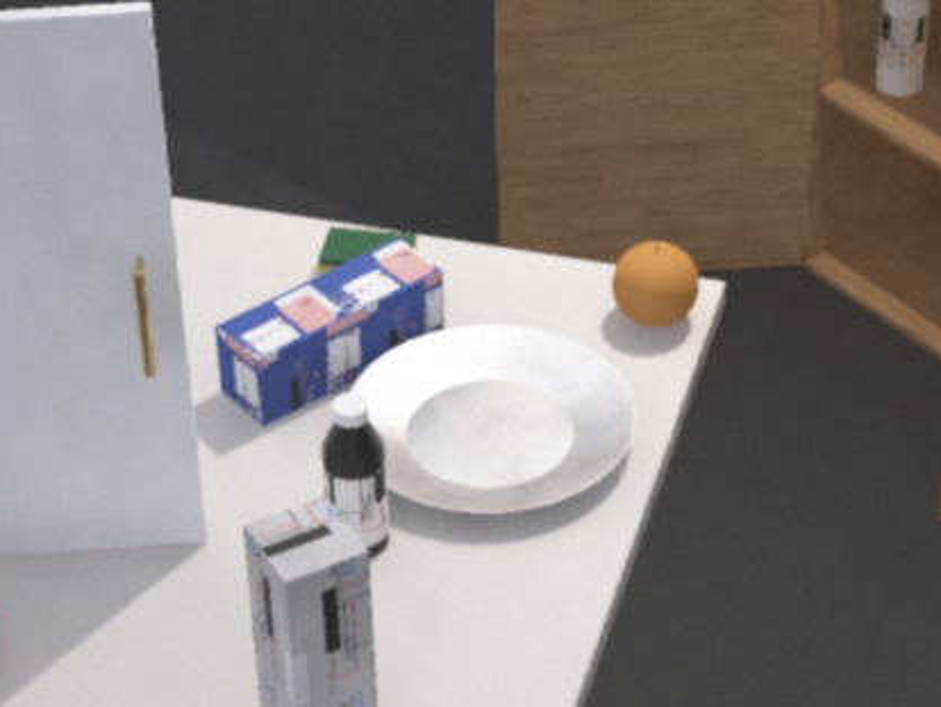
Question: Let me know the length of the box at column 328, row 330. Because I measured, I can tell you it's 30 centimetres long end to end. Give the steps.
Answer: Actual size = 30.0 cm (from the question)
Answer: 30.0 cm
